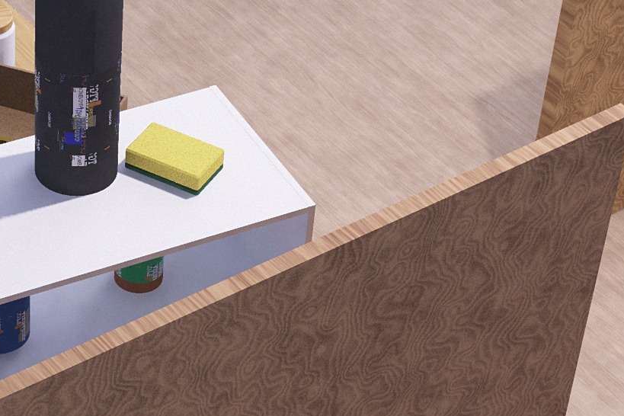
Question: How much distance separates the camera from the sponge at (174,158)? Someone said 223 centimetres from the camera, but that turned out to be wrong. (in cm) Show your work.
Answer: True span ≈ 9.5 cm
Endpoints: (132, 141), (216, 175)
Span in the image = √((216 − 132)² + (175 − 141)²) = 91 px
Focal length ≈ 2260 px
Distance from the camera = focal length × true span / span in the image = 2260 × 9.5 / 91 = 235.9 cm
